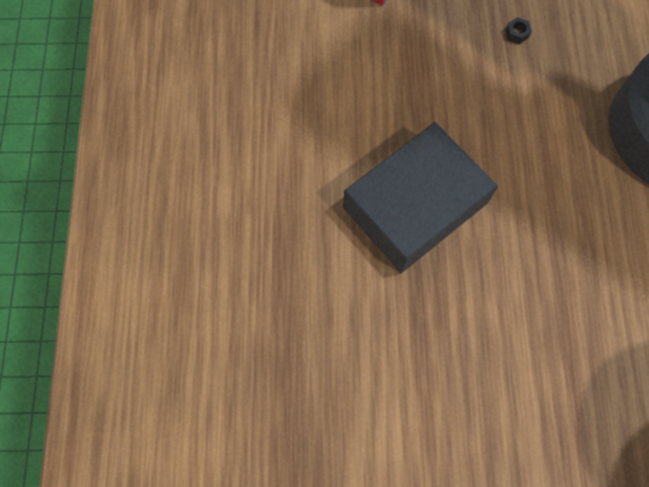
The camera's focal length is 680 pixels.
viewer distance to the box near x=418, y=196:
13.7 inches
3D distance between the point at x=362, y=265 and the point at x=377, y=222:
1.2 inches
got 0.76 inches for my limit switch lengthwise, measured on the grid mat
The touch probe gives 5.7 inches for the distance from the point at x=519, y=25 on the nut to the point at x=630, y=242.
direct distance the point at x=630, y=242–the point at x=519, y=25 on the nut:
5.7 inches
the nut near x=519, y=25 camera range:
16.1 inches
